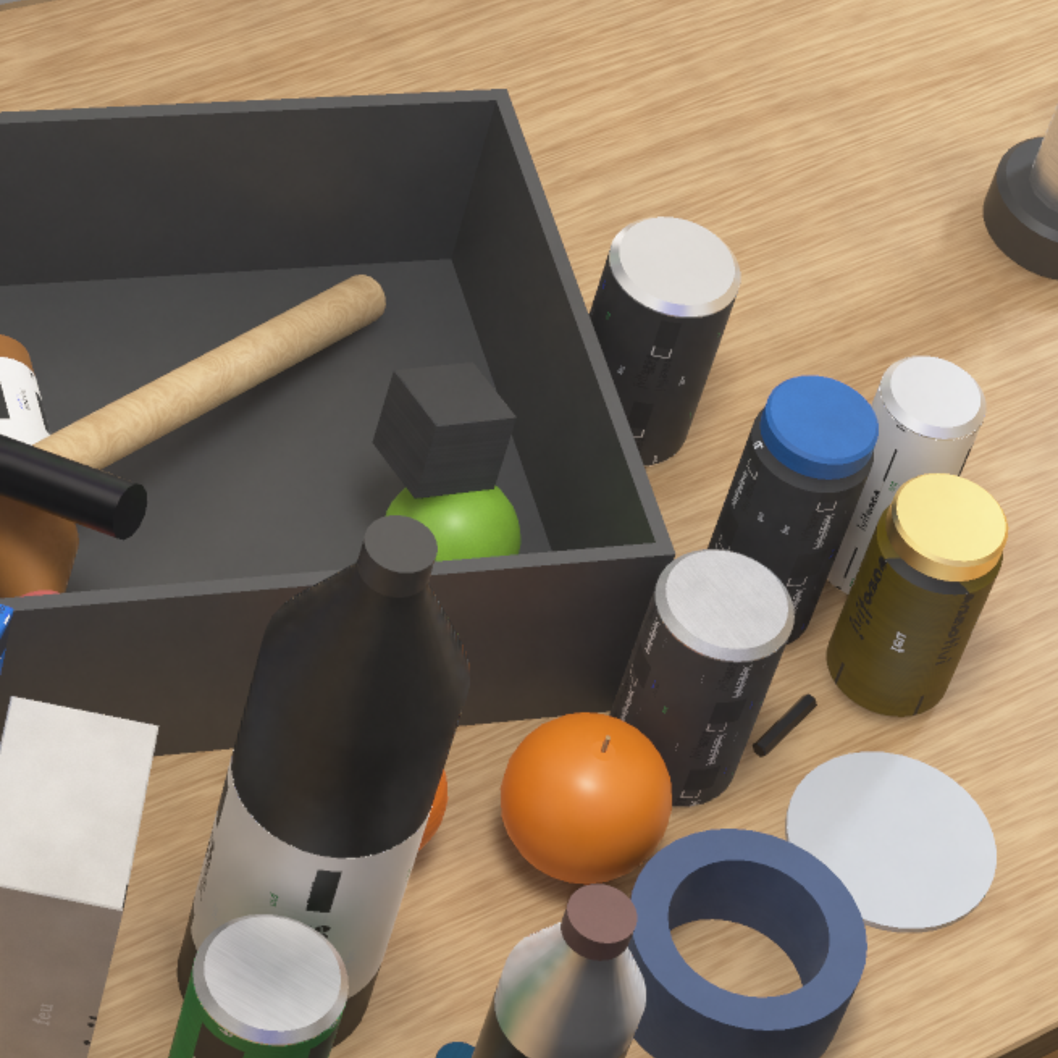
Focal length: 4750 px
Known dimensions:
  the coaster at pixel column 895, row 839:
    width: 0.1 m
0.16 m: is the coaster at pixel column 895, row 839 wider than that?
no
